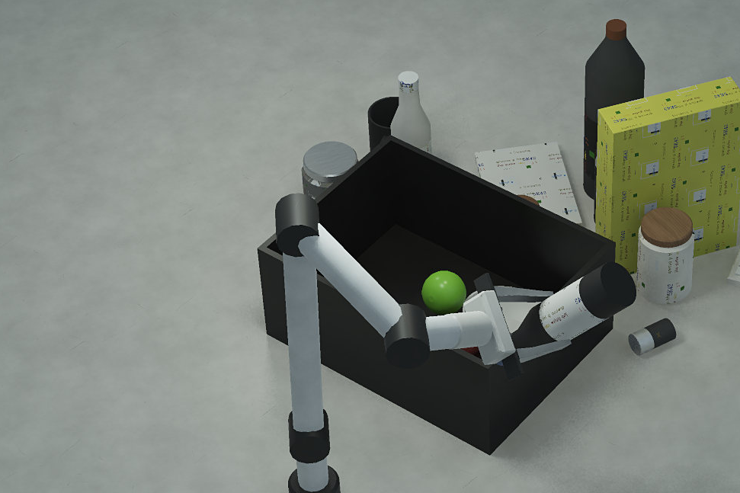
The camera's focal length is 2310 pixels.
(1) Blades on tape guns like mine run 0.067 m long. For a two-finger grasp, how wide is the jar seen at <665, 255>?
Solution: About 0.08 m.
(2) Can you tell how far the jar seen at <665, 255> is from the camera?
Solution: About 3.3 m.
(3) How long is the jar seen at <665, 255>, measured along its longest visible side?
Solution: About 0.14 m.
